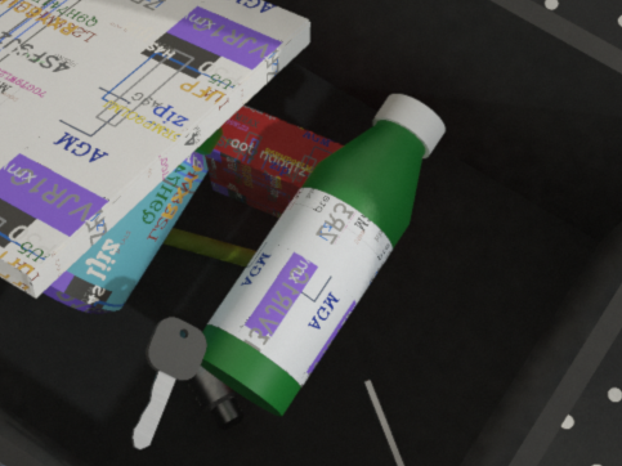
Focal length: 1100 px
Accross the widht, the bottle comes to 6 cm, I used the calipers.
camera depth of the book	55.8 cm
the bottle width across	6 cm
